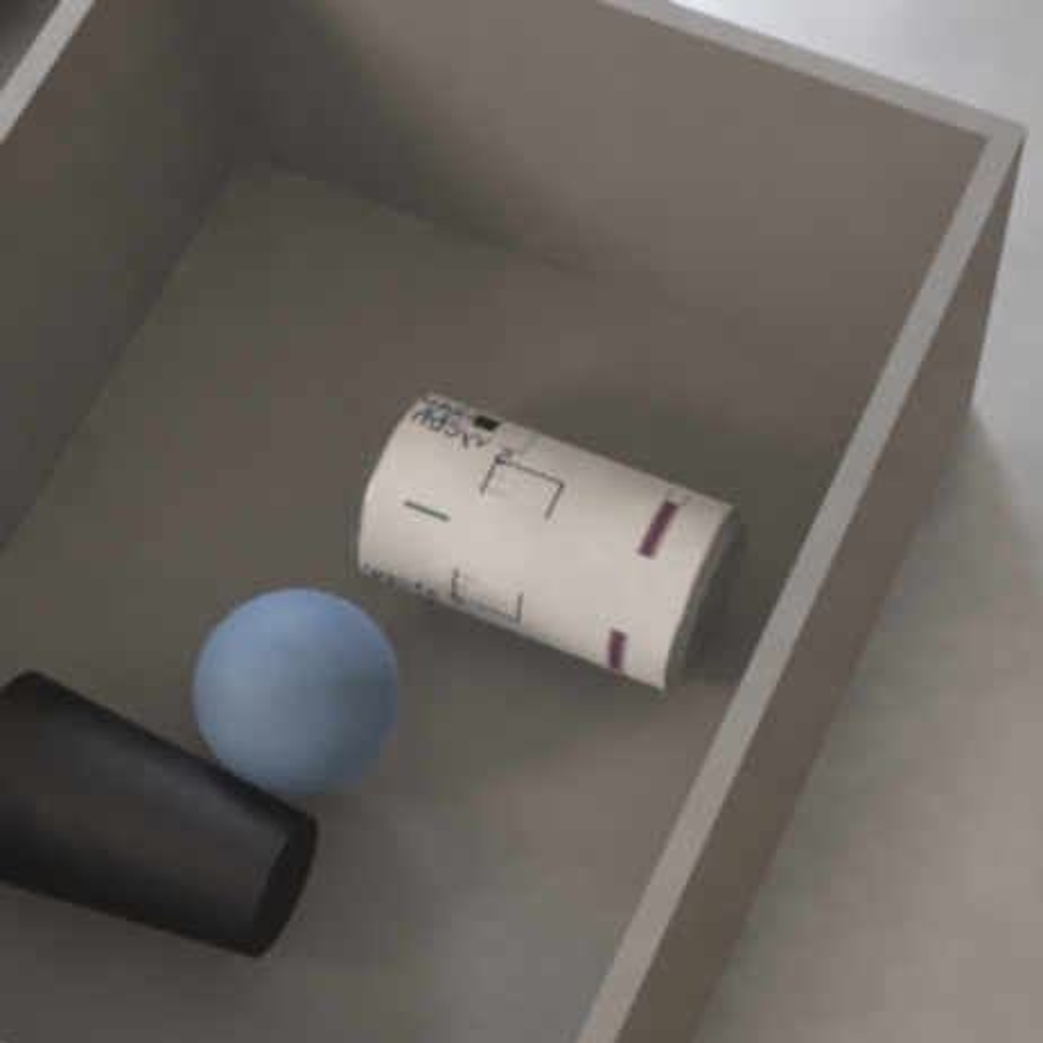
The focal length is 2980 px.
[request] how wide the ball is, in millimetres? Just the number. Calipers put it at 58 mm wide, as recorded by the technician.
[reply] 58
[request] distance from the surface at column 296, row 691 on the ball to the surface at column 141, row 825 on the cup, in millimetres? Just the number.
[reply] 57
